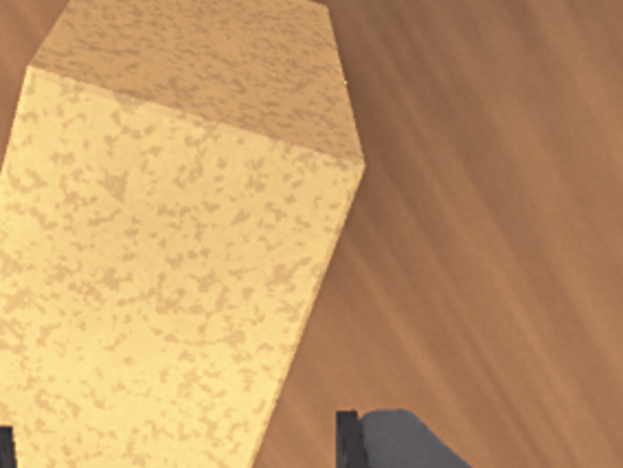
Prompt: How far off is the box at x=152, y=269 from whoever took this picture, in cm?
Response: That's 13.6 cm.

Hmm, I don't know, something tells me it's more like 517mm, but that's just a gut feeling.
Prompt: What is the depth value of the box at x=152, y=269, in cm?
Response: The camera is 13.6 cm from the box at x=152, y=269.

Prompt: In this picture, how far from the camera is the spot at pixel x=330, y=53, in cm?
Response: Roughly 17.4 cm from the viewpoint.

